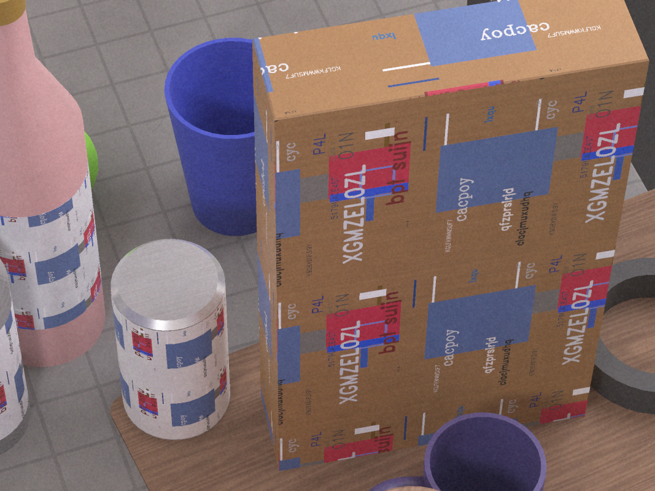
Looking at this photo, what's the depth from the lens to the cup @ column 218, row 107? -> The camera is 1.458 meters from the cup @ column 218, row 107.
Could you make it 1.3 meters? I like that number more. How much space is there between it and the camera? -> About 1.458 meters.
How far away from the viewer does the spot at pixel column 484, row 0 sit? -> About 1.367 meters.
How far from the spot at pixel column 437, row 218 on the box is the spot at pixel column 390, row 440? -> It comes to 0.211 meters.
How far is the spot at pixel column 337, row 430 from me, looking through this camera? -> I'd say 1.331 meters.
